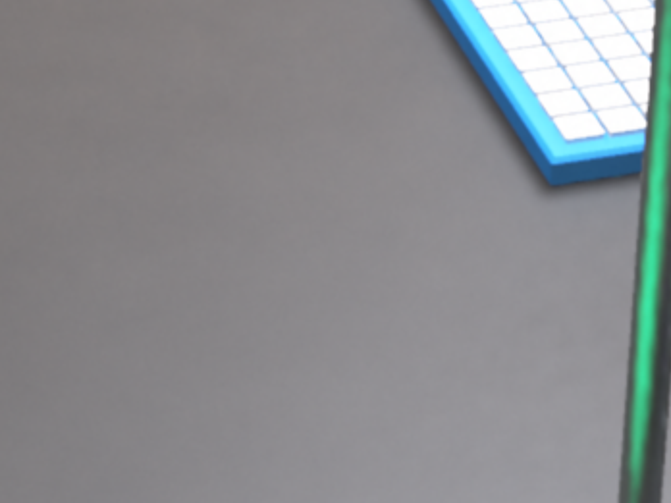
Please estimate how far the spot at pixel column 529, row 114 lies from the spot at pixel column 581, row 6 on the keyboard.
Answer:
3.6 inches
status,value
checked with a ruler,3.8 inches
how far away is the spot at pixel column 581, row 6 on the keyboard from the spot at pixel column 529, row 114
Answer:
3.8 inches
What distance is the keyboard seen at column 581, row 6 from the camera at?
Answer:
49.8 inches
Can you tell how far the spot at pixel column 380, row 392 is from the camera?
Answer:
41.2 inches
